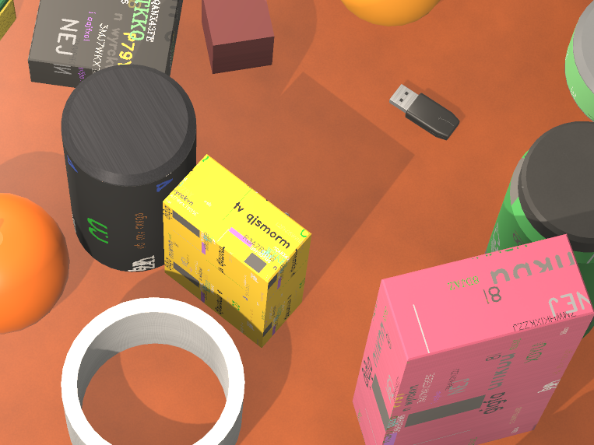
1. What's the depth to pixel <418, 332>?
90.5 cm
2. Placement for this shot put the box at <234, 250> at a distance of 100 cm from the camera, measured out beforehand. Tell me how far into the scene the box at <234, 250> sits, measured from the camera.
100 cm
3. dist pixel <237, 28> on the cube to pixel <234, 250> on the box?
16.9 cm
